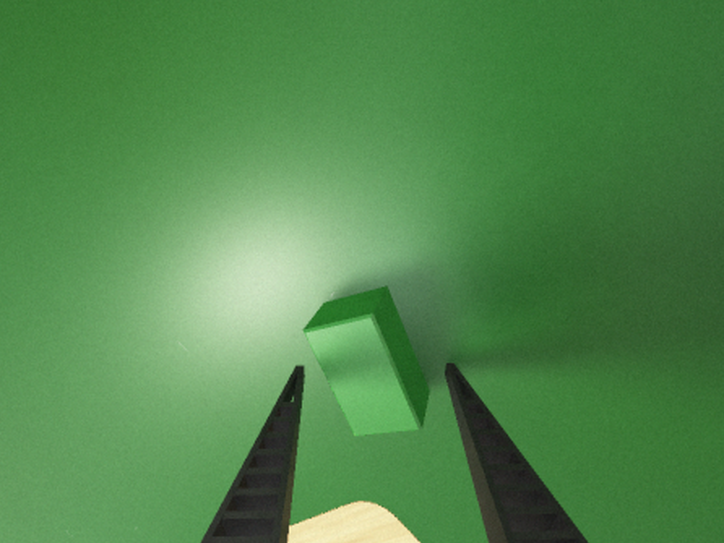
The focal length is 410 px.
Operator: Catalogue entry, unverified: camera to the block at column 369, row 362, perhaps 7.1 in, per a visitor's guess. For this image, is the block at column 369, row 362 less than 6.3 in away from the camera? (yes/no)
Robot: Yes
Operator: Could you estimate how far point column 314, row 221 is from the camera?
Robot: It's about 5.9 in away.
